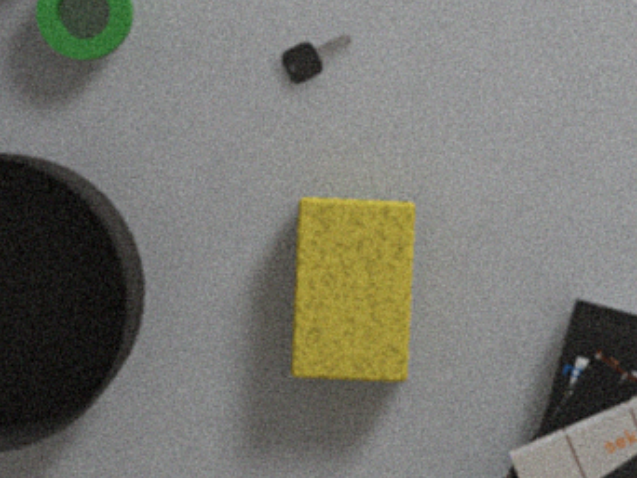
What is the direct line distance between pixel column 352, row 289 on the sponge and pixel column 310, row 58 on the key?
roughly 0.5 ft
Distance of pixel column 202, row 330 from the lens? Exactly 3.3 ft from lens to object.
I'll go with the given 3.3 ft.
